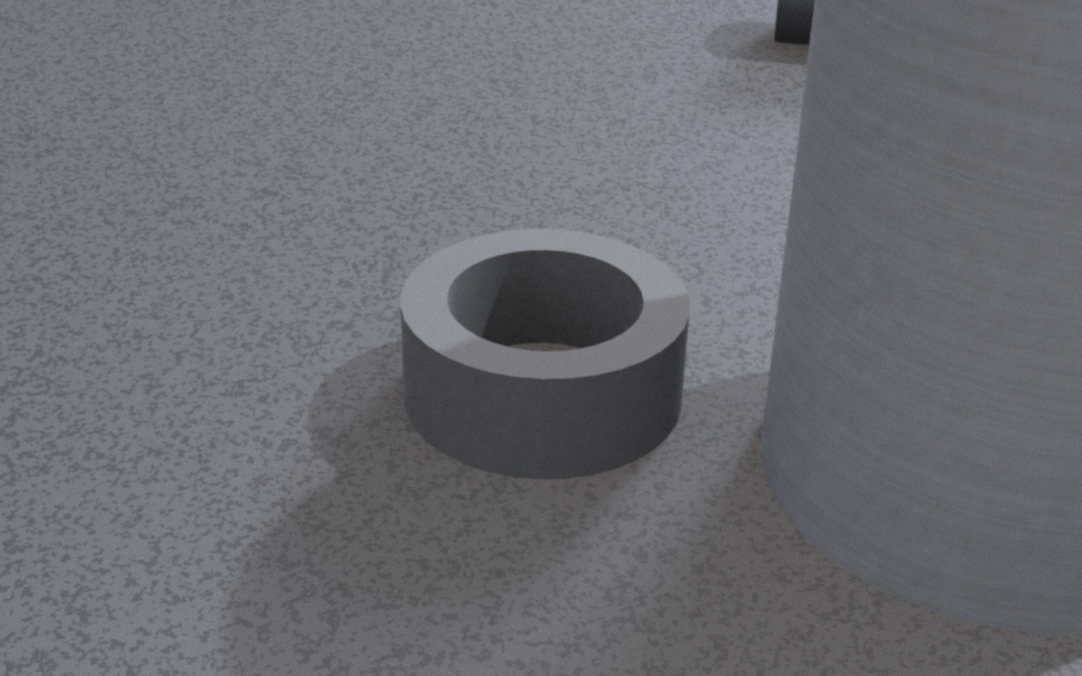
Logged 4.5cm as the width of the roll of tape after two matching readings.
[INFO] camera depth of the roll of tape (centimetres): 22.7
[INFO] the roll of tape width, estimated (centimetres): 4.5
